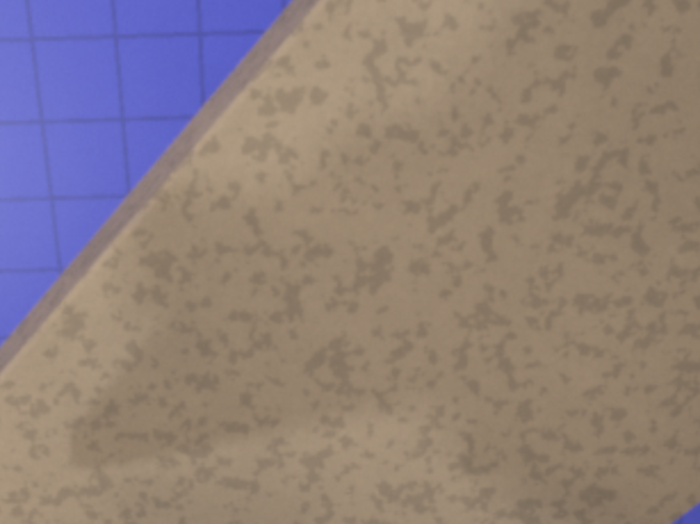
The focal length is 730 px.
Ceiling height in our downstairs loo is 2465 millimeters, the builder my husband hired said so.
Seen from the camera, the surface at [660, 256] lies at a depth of 102 millimeters.
